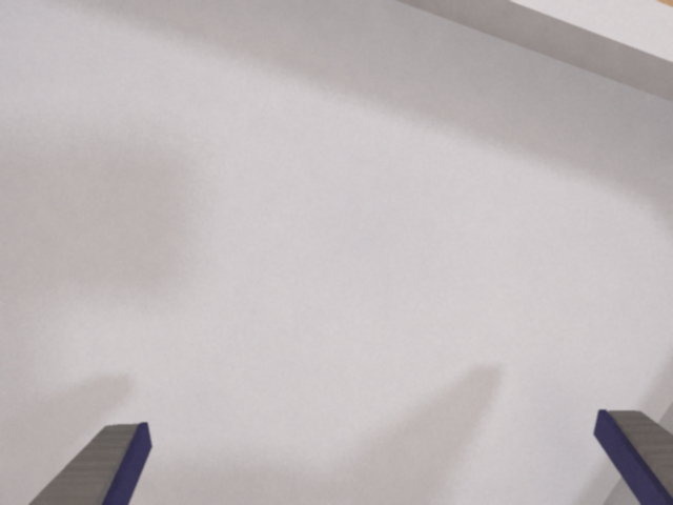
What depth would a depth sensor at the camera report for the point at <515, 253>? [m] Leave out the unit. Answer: 0.152
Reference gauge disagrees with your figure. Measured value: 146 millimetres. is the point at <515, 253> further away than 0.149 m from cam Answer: No.
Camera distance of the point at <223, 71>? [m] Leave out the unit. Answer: 0.127
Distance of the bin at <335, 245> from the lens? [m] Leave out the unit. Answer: 0.144
